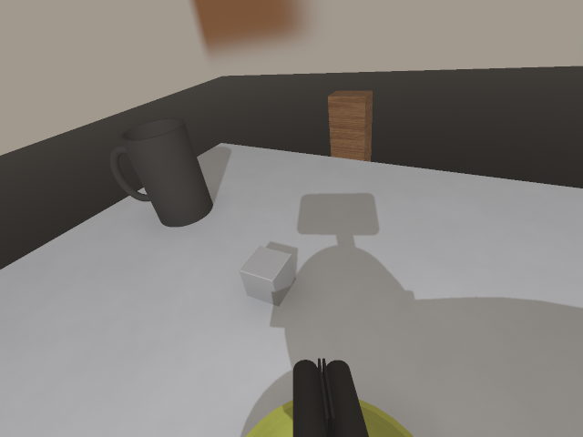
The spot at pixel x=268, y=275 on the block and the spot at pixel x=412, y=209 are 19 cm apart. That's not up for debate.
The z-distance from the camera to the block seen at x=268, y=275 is 23.3 cm.
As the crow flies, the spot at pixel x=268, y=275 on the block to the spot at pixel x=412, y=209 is 19 cm.
